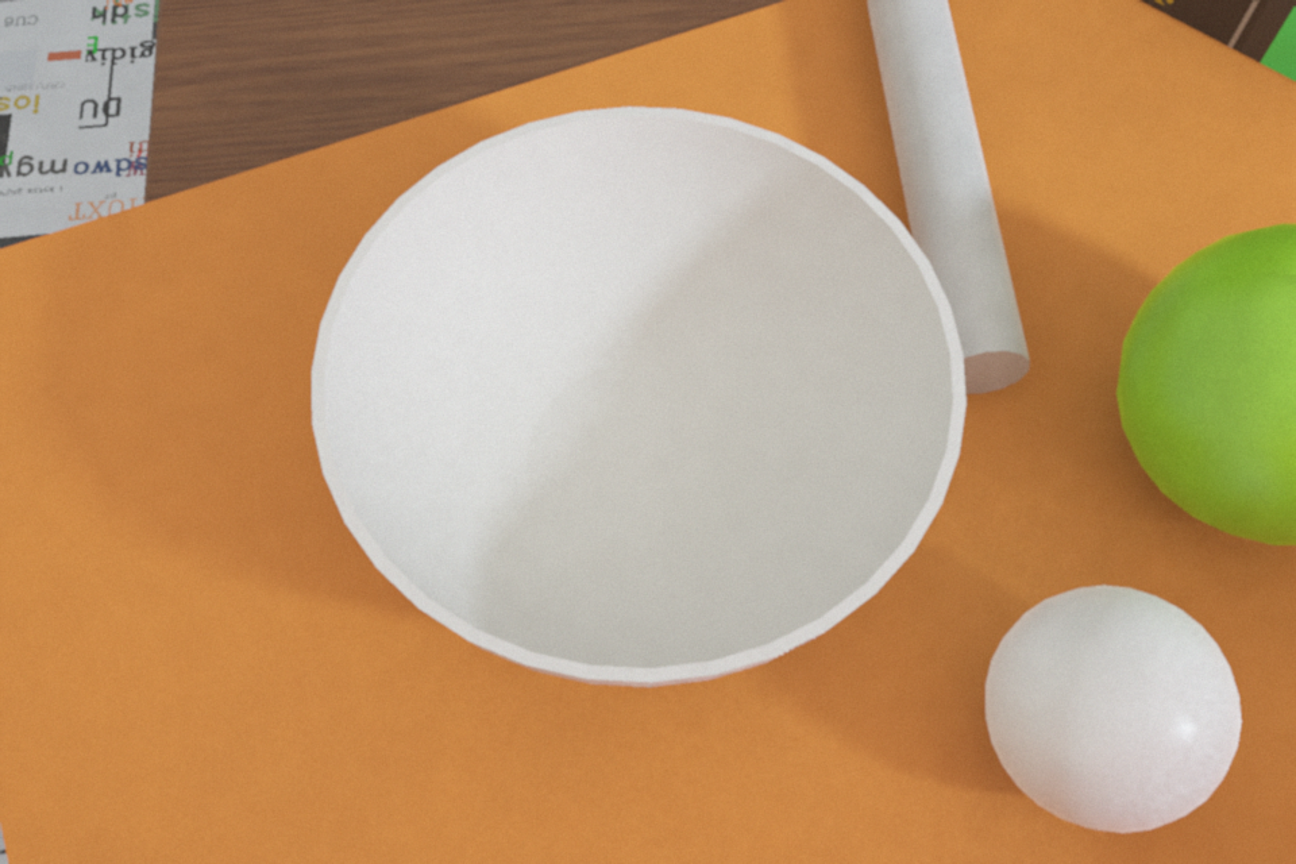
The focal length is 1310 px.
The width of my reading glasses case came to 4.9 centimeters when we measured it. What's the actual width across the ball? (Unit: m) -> 0.055 m.
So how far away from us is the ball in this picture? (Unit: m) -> 0.284 m.
